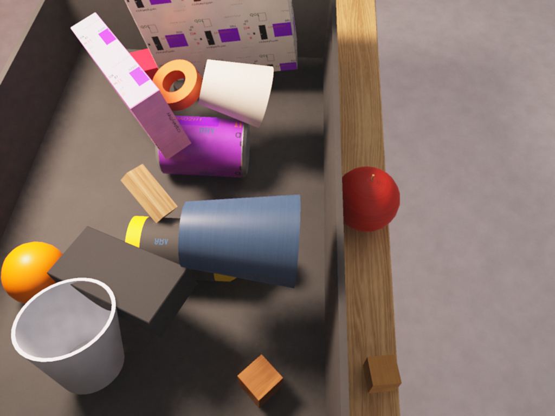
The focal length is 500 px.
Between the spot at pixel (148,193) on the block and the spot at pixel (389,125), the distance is 52 inches.
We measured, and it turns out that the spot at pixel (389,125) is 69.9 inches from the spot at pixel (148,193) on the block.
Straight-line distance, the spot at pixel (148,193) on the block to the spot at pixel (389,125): 69.9 inches.
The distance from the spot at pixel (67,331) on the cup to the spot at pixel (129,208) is 9.6 inches.
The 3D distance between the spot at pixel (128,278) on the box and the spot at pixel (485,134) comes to 80.8 inches.
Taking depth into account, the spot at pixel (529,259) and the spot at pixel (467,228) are 9.9 inches apart.
